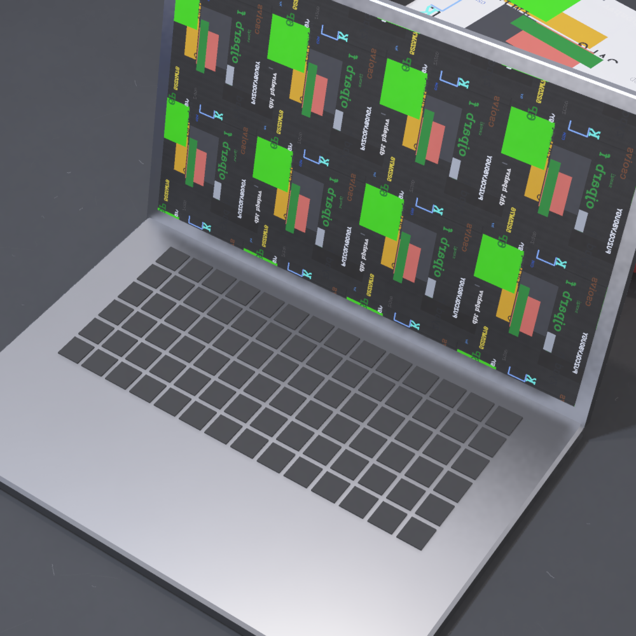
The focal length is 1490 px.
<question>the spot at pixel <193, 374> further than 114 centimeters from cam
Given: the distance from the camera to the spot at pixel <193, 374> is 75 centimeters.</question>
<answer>No.</answer>
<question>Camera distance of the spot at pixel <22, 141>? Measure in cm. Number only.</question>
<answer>90</answer>
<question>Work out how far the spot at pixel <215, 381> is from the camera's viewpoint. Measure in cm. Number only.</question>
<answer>75</answer>
